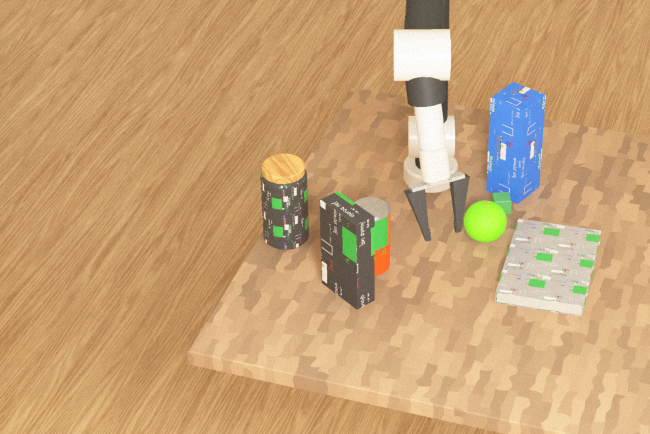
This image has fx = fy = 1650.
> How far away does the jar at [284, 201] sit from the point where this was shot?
approx. 2.74m
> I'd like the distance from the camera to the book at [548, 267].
approx. 2.72m
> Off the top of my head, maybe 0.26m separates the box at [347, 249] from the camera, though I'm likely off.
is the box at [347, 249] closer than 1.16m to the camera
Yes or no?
no
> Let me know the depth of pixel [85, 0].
approx. 5.2m
